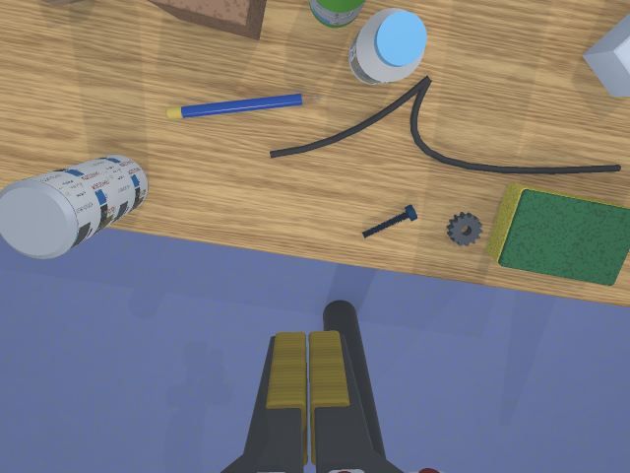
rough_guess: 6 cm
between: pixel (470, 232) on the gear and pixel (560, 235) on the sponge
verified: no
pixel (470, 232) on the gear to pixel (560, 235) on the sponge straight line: 8 cm
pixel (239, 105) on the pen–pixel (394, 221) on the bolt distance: 17 cm
